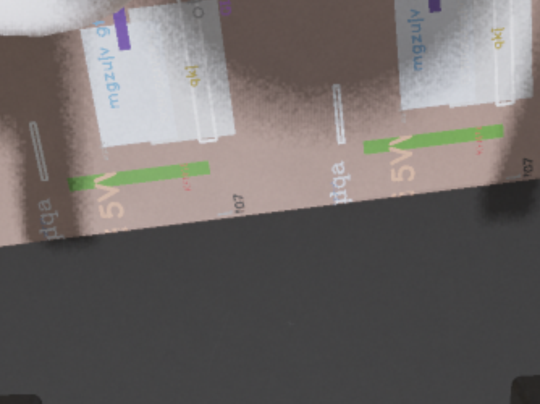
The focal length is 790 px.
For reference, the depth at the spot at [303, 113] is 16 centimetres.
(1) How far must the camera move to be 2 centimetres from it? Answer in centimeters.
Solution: 14
